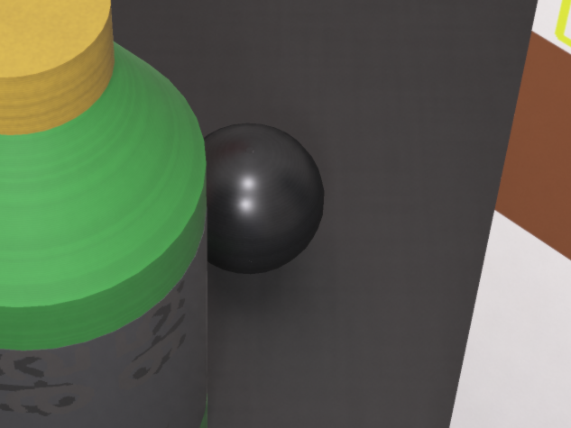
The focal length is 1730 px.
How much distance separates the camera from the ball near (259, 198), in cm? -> About 36 cm
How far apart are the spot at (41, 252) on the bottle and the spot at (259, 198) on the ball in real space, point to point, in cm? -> About 10 cm
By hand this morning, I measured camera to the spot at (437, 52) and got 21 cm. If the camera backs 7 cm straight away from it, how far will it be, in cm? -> 28 cm
